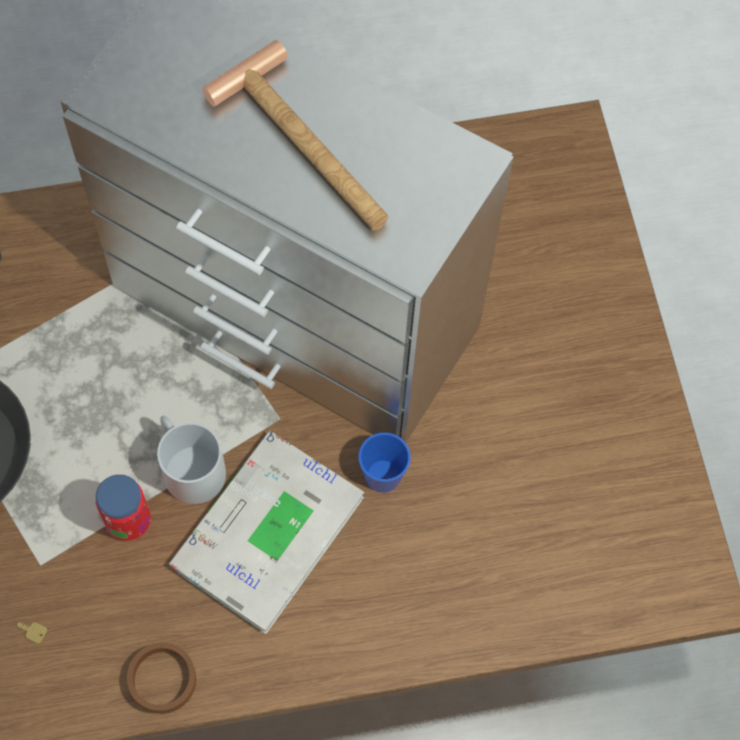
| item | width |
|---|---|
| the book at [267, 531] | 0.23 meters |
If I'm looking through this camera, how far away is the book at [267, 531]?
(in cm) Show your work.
Real size ~ 23.0 cm (your figure)
Endpoints: (220, 496), (315, 564)
Apparent size = sqrt((315 - 220)**2 + (564 - 496)**2) = 117 px
Focal length ~ 1550 px
Depth = focal length * real size / apparent size = 1550 * 23.0 / 117 = 304.7 cm
